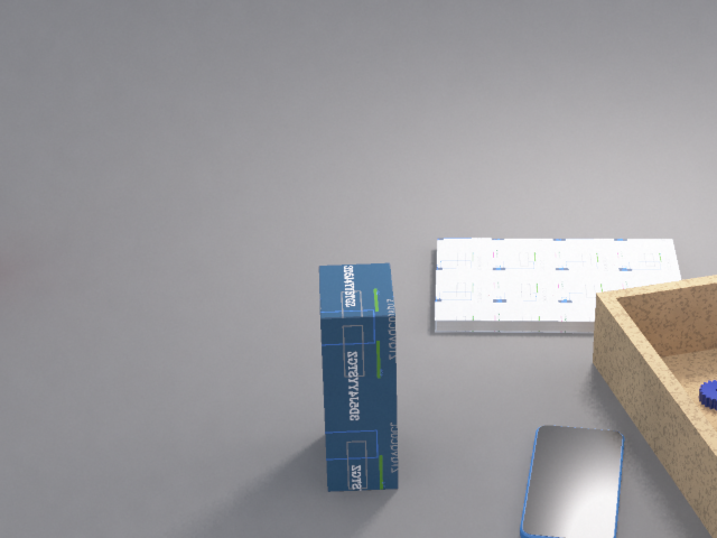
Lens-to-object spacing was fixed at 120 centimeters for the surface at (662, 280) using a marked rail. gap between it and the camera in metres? 1.2 m.
